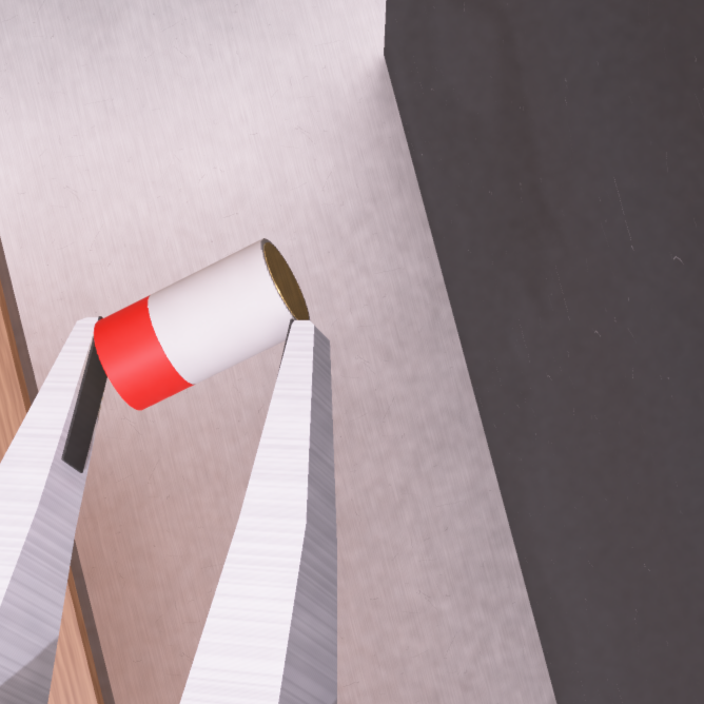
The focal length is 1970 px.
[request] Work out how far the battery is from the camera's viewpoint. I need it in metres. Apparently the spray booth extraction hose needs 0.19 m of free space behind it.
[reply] 0.494 m.
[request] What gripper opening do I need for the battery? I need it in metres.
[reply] 0.025 m.
